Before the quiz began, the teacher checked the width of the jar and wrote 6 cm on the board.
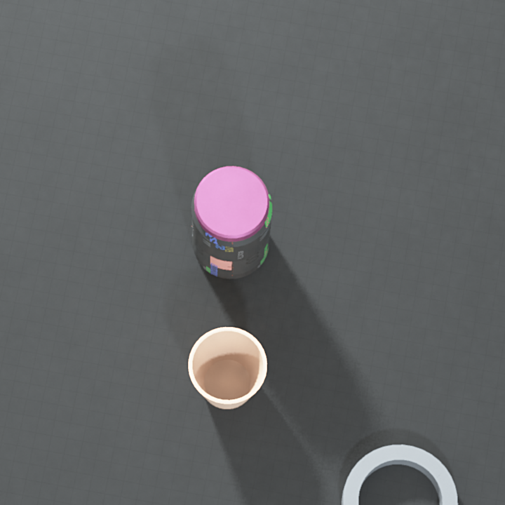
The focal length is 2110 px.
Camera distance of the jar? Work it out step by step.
True size ≈ 6.0 cm (from the question)
Endpoints: (192, 222), (271, 222)
Apparent size = 271 − 192 = 79 px
Depth = focal length × true size ÷ apparent size = 2110 × 6.0 ÷ 79 = 160.3 cm
